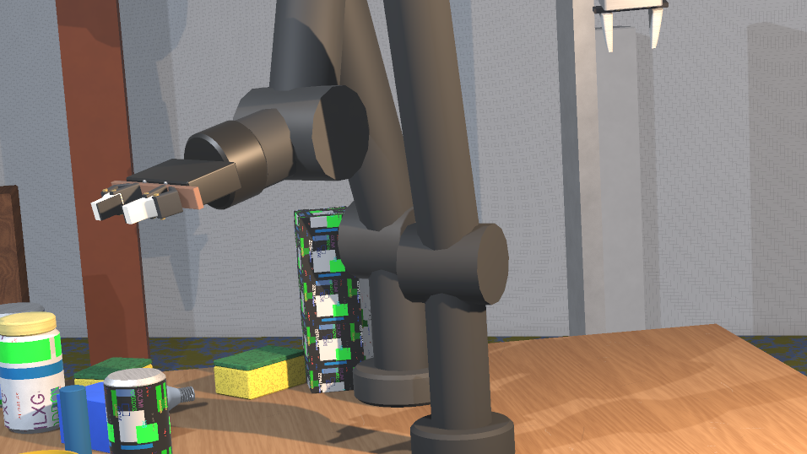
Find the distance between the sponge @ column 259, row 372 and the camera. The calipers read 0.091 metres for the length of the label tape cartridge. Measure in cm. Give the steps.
Real size: about 10.6 cm
Edge pixels: (216, 384), (304, 360)
Size in the image = sqrt((304 - 216)^2 + (384 - 360)^2) = 91 px
Focal length: about 1650 px
Depth = focal length * real size / size in the image = 1650 * 10.6 / 91 = 192.2 cm
